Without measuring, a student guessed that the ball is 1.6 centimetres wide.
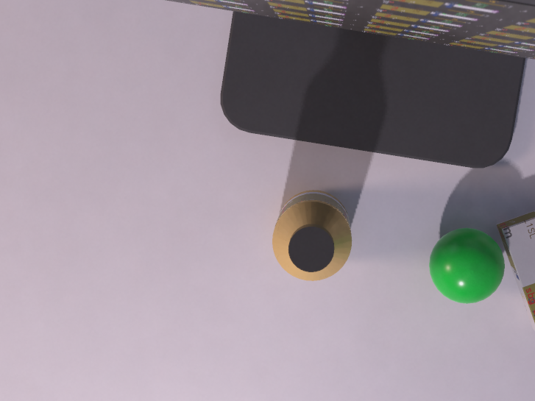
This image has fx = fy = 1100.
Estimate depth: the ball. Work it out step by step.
Physical size ≈ 5.4 cm
Opposite edges: (440, 239), (493, 292)
Apparent size = √((493 − 440)² + (292 − 239)²) = 75 px
Depth = focal length × physical size ÷ apparent size = 1100 × 5.4 ÷ 75 = 79.2 cm
